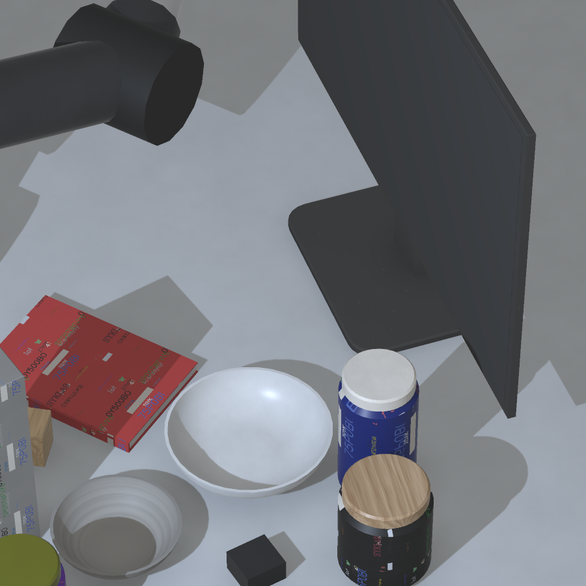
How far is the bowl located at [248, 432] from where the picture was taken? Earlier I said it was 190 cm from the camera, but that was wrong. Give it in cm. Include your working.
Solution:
True size ≈ 15.6 cm
Edges: (164, 432), (332, 432)
Apparent size = 332 - 164 = 168 px
Focal length ≈ 2990 px
Depth = focal length × true size / apparent size = 2990 × 15.6 / 168 = 277.6 cm
